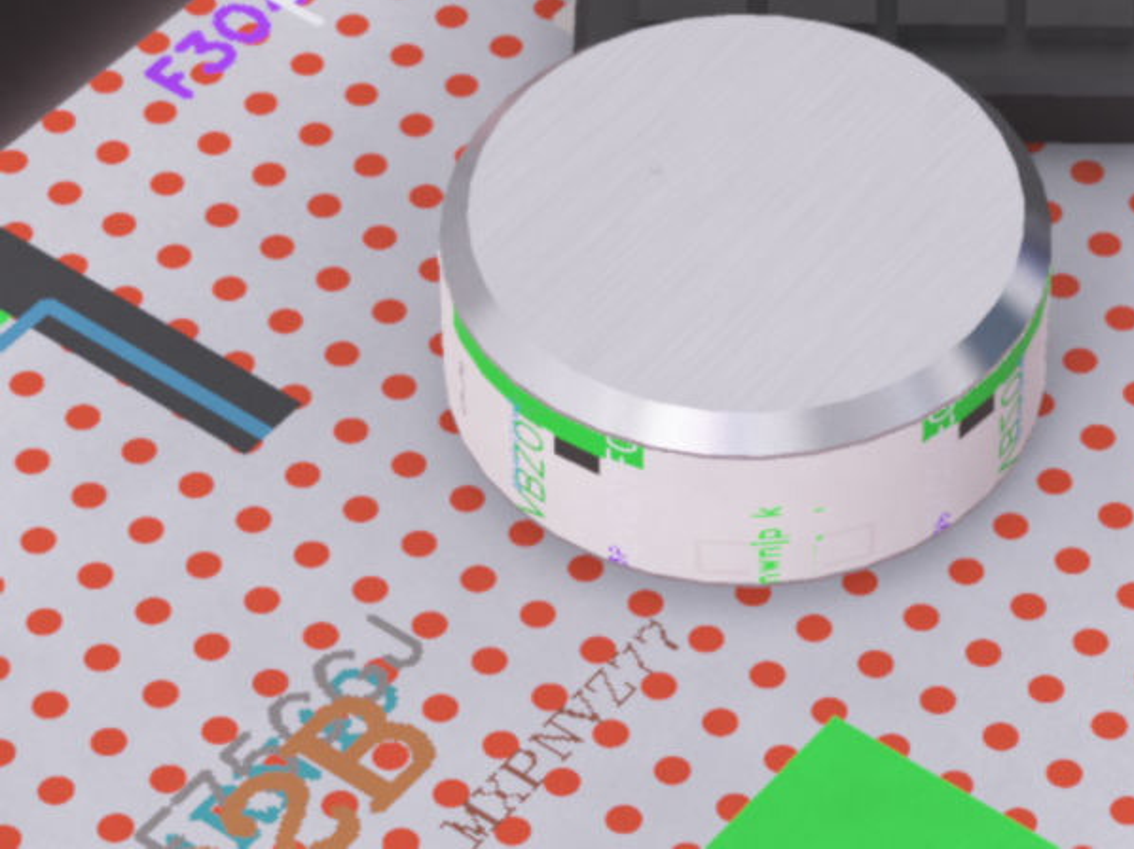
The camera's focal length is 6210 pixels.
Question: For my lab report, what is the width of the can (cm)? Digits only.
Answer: 8.3

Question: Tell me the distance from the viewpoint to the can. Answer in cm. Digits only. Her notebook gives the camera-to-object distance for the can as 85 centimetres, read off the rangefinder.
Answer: 85

